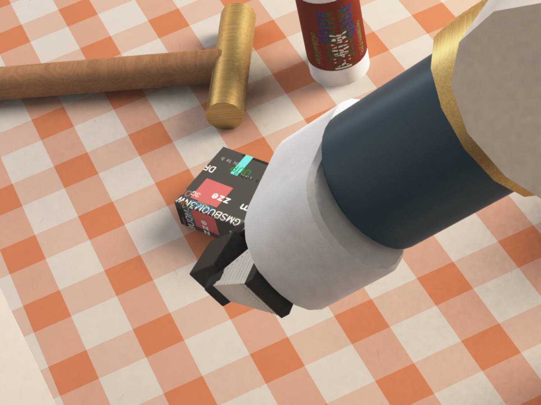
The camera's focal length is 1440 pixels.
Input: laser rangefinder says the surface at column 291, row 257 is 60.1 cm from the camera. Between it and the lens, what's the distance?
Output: According to the information above, 60.1 cm.
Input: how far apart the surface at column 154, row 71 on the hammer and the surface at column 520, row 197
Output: It comes to 28.8 cm.
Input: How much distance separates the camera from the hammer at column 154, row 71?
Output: The camera is 105.4 cm from the hammer at column 154, row 71.
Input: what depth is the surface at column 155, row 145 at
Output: It's 103 cm away.
